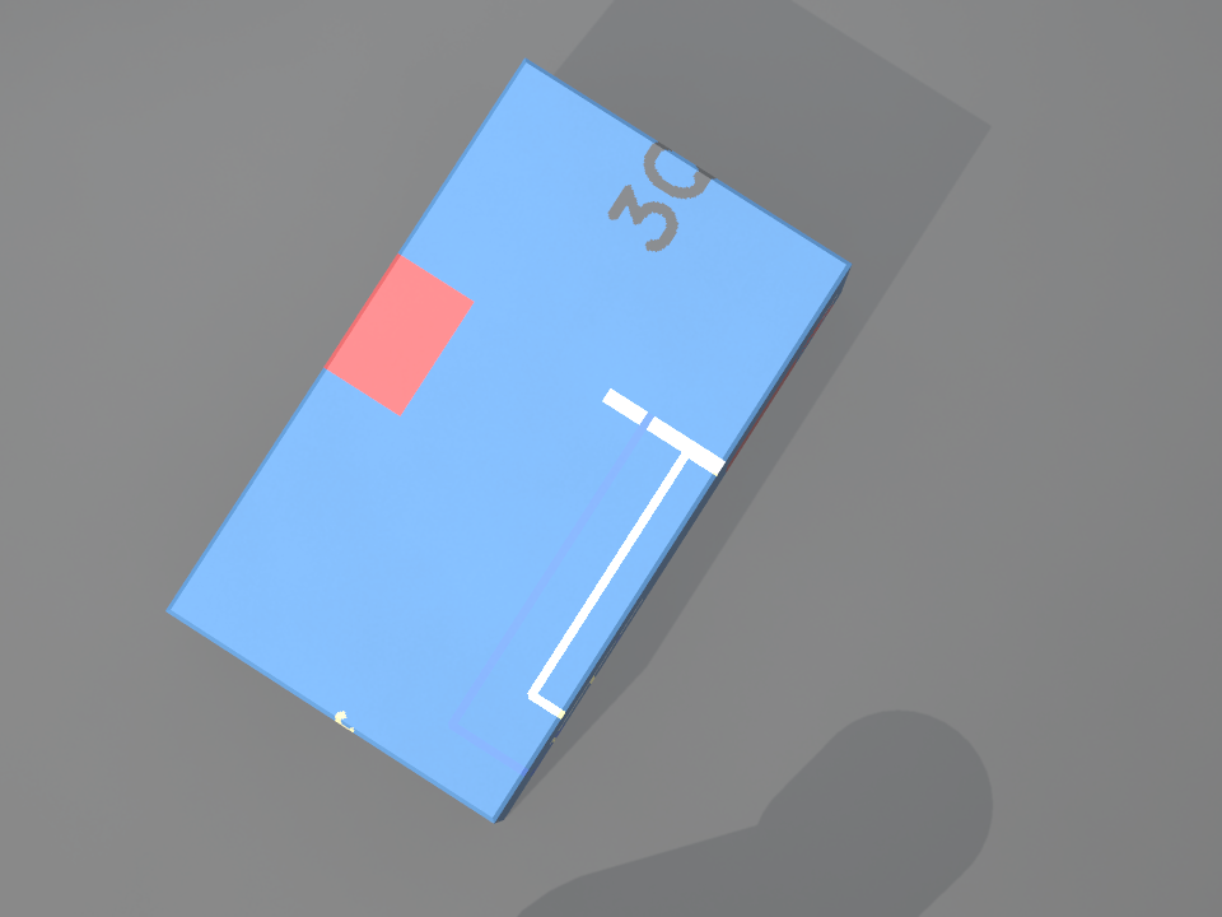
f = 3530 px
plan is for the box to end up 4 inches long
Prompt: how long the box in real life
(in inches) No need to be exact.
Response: 5 inches

